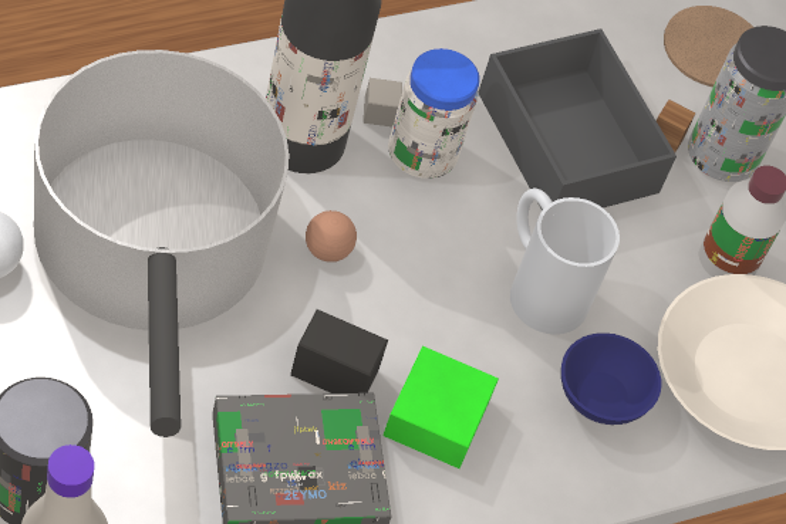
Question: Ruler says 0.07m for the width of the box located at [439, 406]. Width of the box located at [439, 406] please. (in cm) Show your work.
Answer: Physical span ≈ 7.0 cm, as given
There's nothing to calculate: the width is 7.0 cm.
